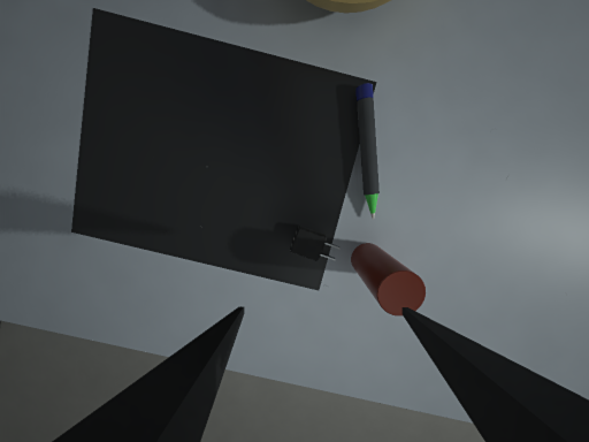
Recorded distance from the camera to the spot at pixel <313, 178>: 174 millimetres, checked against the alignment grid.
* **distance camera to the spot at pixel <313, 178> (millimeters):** 174
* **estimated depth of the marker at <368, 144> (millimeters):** 159
